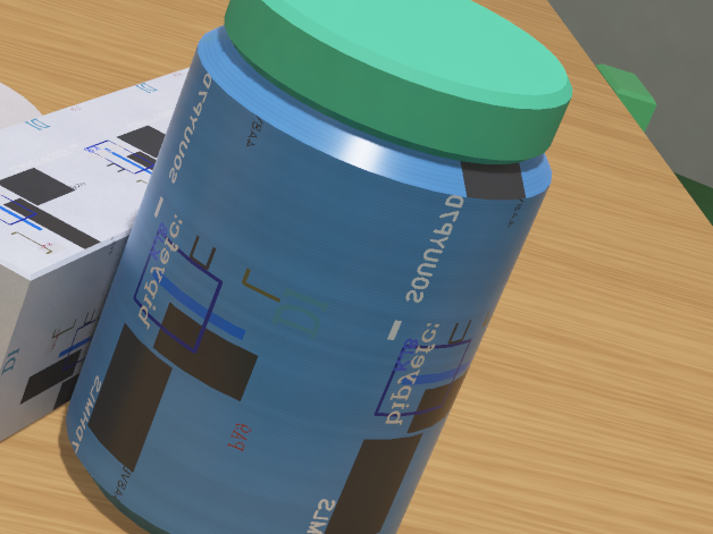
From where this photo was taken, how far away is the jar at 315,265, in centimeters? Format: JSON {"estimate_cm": 38.9}
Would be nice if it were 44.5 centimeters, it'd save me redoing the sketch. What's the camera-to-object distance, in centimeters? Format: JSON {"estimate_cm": 38.9}
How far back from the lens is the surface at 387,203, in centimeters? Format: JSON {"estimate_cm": 38.4}
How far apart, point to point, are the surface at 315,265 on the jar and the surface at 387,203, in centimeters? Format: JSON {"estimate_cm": 1.9}
